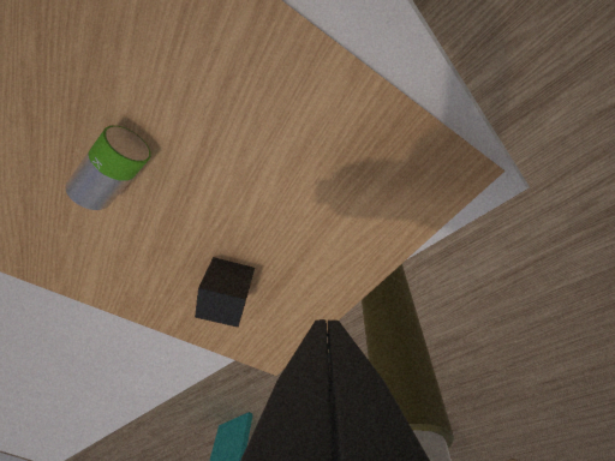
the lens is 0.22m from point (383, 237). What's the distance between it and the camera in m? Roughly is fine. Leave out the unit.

0.22

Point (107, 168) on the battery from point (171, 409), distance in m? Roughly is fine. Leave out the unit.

2.66

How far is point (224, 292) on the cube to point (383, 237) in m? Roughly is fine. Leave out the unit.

0.12

